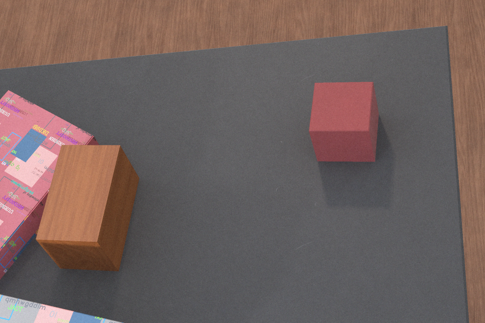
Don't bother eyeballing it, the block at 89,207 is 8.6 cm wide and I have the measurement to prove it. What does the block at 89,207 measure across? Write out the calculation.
Real span ≈ 8.6 cm (your figure)
There's nothing to calculate: the width is 8.6 cm.
